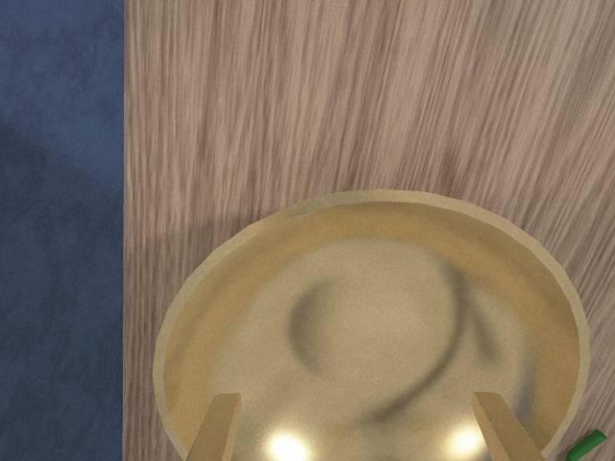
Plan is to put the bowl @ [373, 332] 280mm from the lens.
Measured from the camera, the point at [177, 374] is 131mm away.
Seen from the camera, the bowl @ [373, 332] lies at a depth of 156mm.
